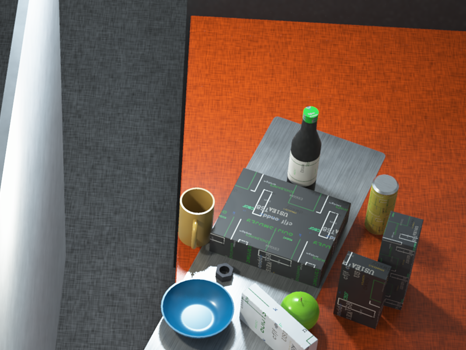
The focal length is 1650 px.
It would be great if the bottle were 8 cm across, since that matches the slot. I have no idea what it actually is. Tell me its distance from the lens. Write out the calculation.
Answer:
Physical size ≈ 5.9 cm
Opposite edges: (291, 145), (320, 149)
Apparent size = √((320 - 291)² + (149 - 145)²) = 29 px
Distance from the camera = focal length · physical size / apparent size = 1650 · 5.9 / 29 = 335.7 cm
